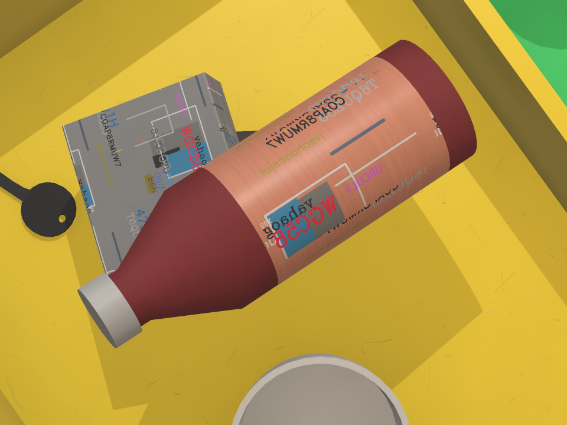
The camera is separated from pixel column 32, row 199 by 34.9 inches.
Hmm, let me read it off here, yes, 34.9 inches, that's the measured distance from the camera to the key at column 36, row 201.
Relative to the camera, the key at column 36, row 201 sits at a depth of 34.9 inches.
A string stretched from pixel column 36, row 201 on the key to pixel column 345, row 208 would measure 7.9 inches.
